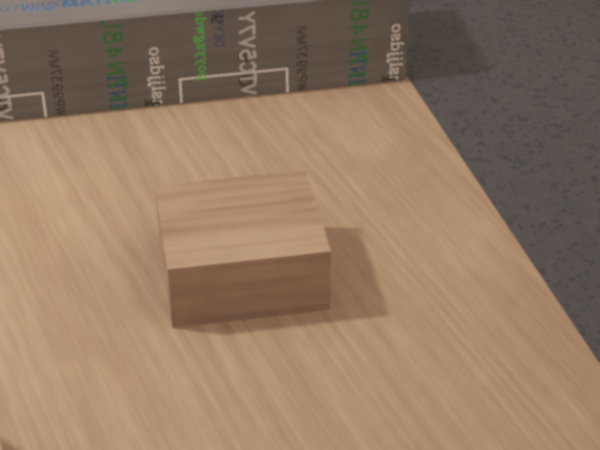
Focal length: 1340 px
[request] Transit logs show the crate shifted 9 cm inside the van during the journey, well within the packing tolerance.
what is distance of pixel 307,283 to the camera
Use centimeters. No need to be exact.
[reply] about 38 cm
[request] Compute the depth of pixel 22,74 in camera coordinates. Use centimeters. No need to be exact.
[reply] about 46 cm
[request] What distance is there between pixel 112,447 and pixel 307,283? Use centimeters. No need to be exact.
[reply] about 7 cm
